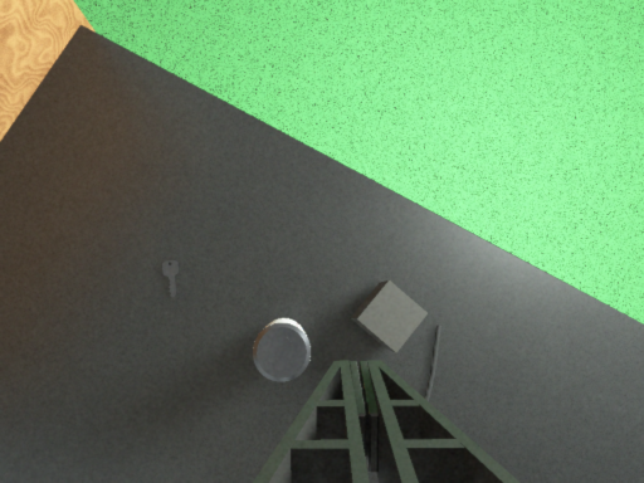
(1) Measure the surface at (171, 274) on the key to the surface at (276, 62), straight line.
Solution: About 1230 millimeters apart.
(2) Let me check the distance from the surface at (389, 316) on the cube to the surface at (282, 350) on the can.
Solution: Around 142 millimeters, point to point.
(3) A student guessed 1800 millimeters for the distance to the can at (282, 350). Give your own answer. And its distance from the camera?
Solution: Depth: 411 millimeters.
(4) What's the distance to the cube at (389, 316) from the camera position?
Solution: Its depth is about 500 millimeters.
